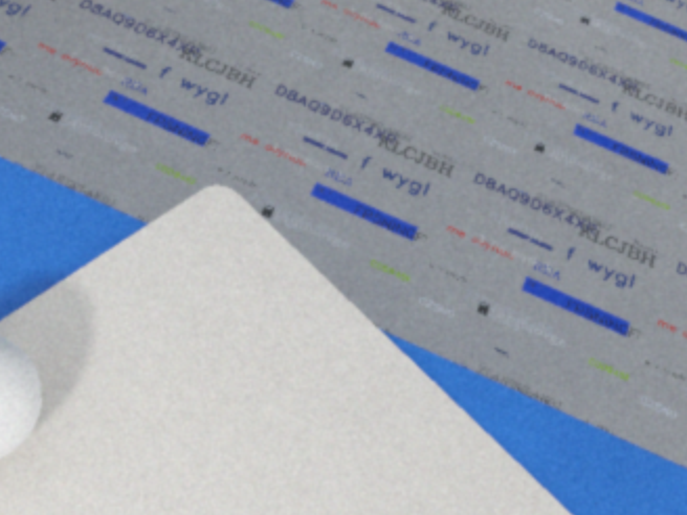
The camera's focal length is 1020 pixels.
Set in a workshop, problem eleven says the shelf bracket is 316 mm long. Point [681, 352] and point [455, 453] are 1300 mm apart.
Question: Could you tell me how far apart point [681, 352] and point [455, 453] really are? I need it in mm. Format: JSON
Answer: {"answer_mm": 1300}

